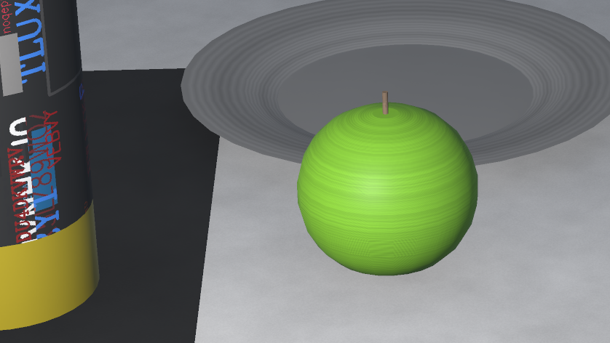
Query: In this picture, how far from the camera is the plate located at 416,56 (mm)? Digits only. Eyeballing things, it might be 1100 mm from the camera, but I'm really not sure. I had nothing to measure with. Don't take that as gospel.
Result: 1336
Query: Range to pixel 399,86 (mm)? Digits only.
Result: 1301
